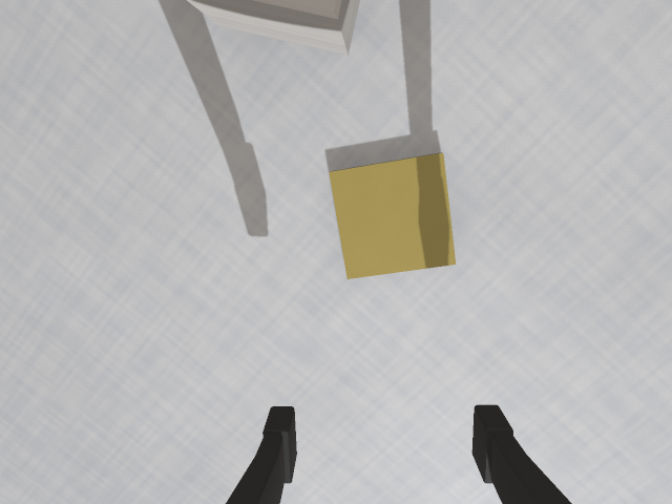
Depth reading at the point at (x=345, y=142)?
Around 17.9 cm.

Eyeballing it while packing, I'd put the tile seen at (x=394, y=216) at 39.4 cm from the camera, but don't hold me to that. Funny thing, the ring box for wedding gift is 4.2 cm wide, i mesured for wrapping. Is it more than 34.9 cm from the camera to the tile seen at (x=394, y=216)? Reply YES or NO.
NO

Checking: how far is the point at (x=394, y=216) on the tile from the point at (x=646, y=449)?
Around 16.1 cm.

